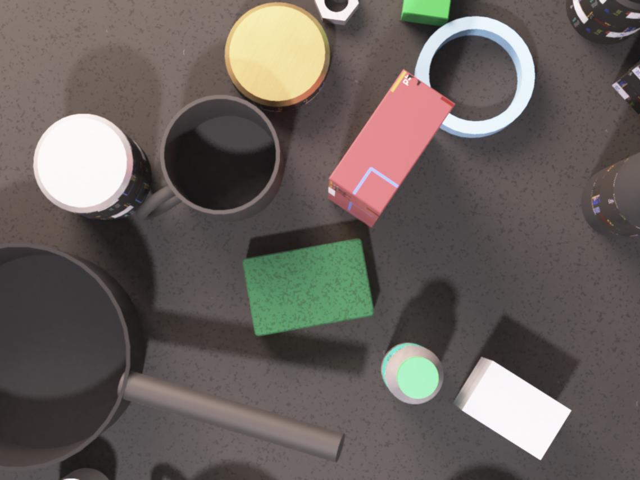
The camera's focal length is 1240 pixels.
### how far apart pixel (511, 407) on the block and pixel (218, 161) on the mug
31 centimeters.

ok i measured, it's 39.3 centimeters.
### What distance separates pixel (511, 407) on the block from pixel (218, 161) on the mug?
39.3 centimeters.

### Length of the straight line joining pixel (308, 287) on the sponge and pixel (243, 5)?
31 centimeters.

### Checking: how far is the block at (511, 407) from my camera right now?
120.5 centimeters.

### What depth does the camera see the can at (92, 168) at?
116.3 centimeters.

